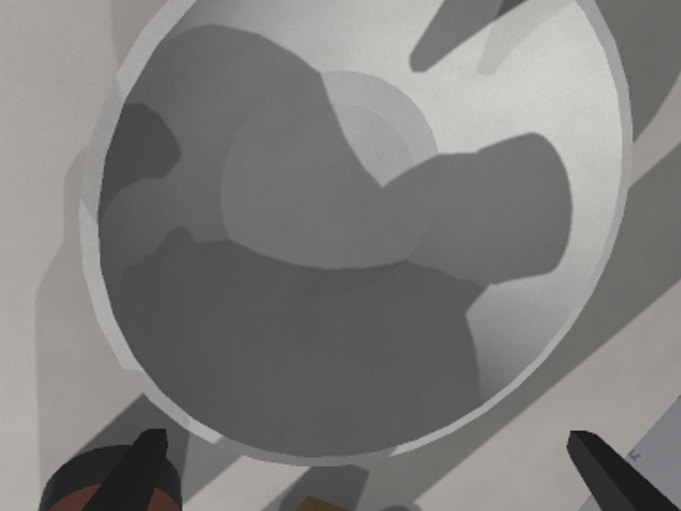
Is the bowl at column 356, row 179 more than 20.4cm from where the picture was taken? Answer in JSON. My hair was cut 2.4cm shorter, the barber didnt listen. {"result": false}
